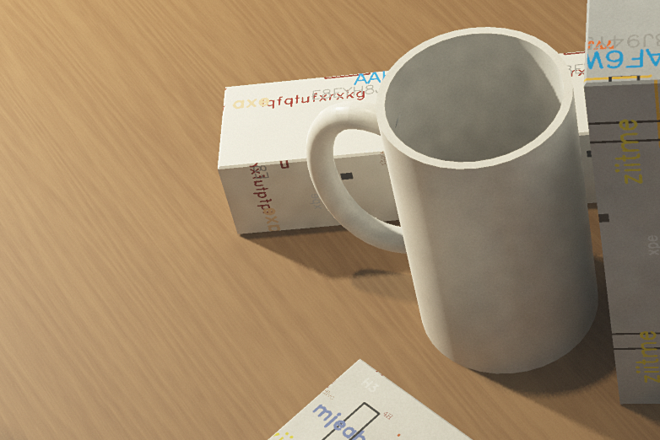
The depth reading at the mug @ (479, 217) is 69.2 centimetres.
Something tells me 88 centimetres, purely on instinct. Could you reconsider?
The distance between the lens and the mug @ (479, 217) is 69.2 centimetres.
